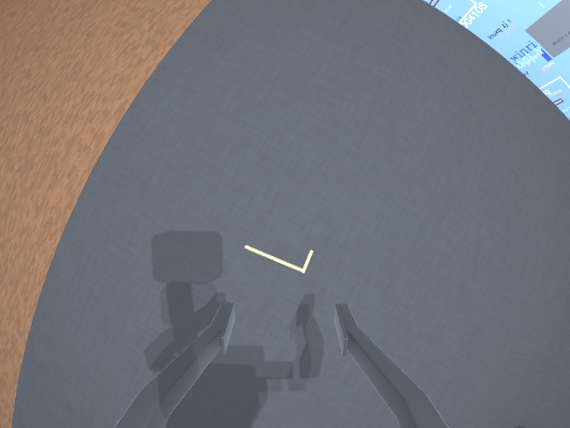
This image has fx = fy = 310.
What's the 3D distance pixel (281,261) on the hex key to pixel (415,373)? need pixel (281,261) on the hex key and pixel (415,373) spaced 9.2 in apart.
6.9 in
